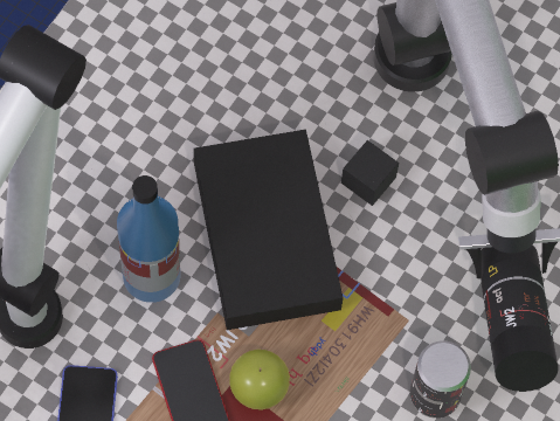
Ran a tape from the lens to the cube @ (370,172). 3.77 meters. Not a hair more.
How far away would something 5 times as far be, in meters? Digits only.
18.85
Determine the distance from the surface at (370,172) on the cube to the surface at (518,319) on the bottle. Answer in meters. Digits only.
0.45
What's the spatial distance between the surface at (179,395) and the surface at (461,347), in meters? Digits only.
0.5
